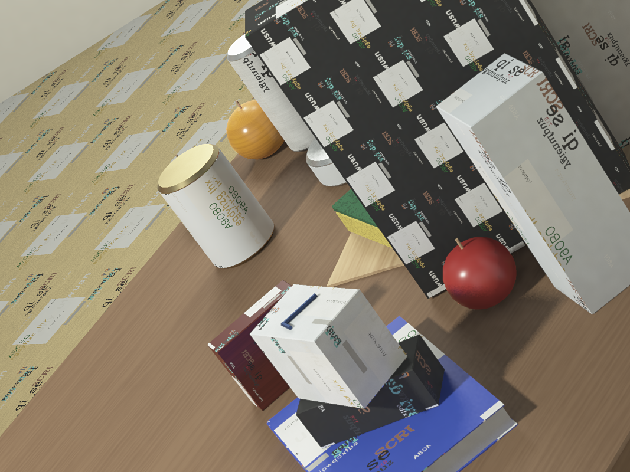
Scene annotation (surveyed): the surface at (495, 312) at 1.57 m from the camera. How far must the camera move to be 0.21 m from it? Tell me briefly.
That comes to 1.36 m.

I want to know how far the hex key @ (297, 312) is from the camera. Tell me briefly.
It's 1.46 m away.

